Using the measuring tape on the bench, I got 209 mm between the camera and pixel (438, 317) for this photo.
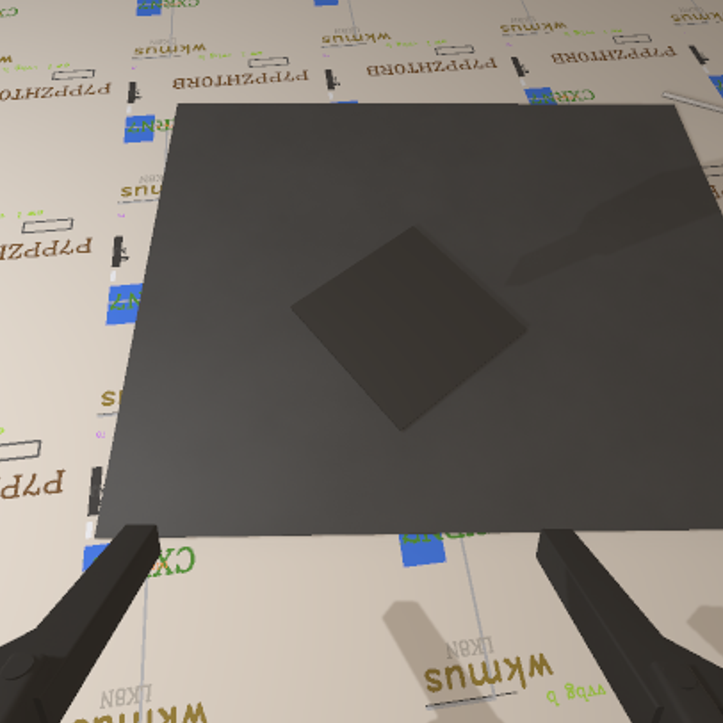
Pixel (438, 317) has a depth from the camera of 209 mm.
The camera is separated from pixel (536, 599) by 160 mm.
